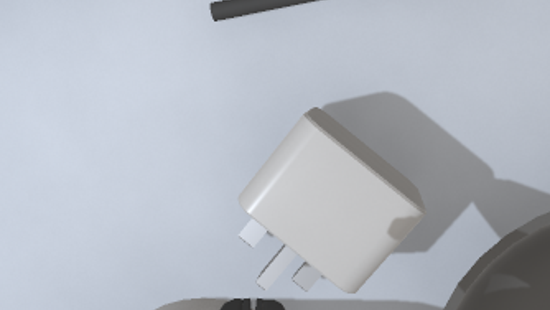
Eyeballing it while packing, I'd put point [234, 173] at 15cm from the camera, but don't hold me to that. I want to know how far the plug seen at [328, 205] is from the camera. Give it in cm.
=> about 14.3cm
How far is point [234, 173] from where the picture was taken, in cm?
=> about 18.5cm
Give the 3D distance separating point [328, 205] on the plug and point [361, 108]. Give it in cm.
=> about 4.4cm
